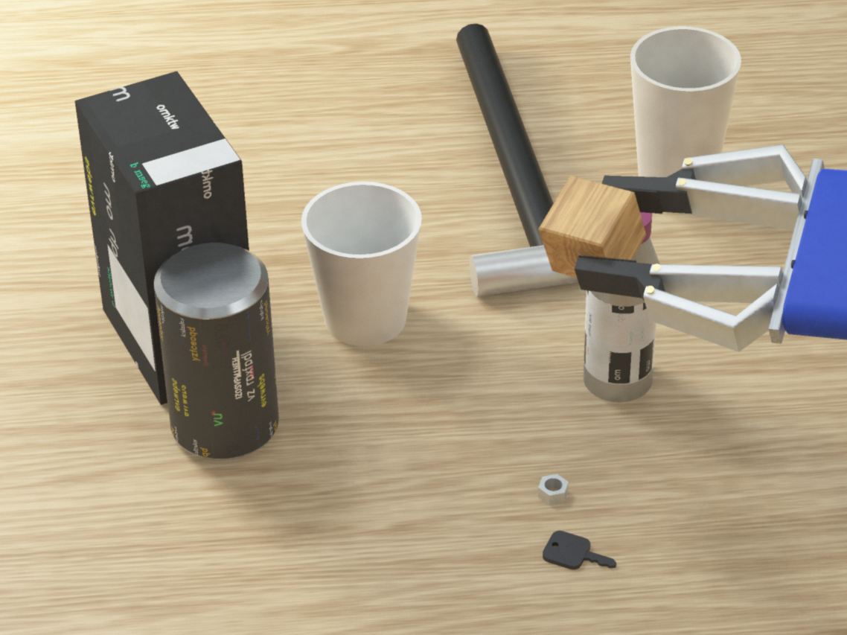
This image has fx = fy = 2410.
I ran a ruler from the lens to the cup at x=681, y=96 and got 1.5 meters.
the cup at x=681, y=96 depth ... 1.5 meters
